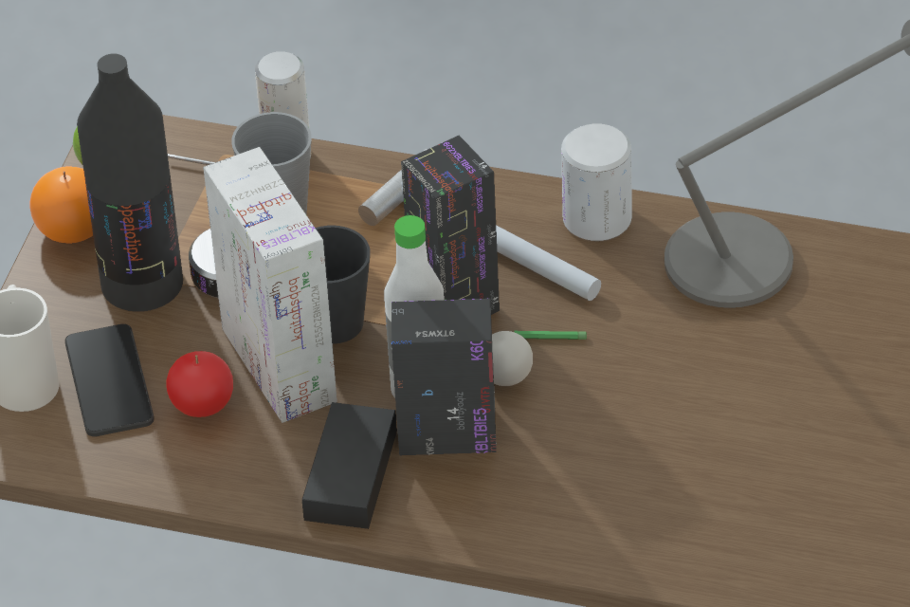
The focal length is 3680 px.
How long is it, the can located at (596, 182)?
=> 12 cm
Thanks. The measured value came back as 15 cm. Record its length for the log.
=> 15 cm
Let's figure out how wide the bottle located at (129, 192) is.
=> 10 cm
